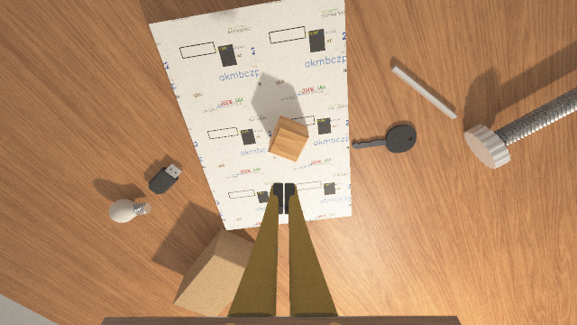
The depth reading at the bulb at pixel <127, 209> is 251 mm.
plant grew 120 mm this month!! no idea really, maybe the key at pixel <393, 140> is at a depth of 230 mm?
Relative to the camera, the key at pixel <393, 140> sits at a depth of 231 mm.
